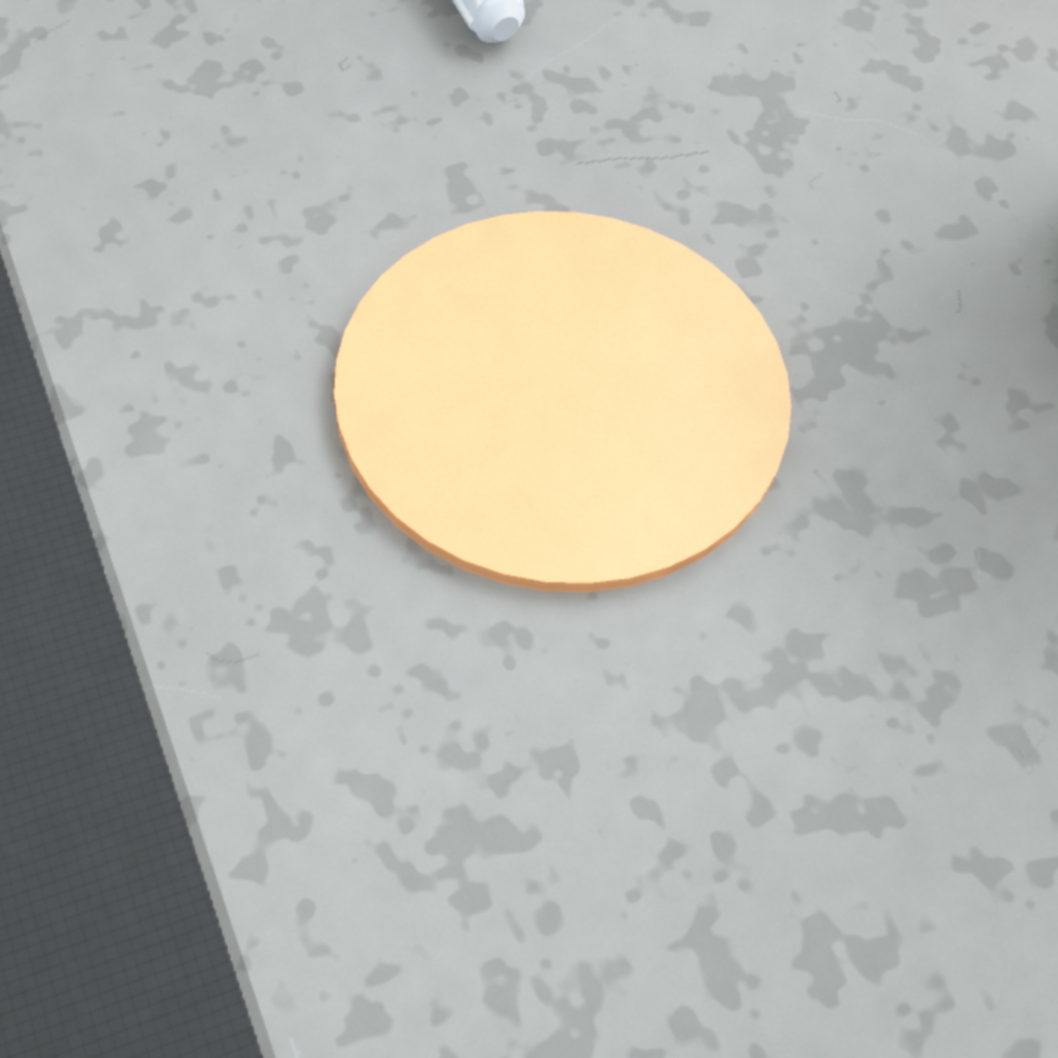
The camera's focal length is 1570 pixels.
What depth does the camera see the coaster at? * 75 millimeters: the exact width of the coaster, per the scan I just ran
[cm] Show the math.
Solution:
True size = 7.5 cm (as stated)
Opposite edges: (335, 401), (789, 401)
Apparent size = 789 - 335 = 454 px
Depth = focal length · true size / apparent size = 1570 · 7.5 / 454 = 25.9 cm
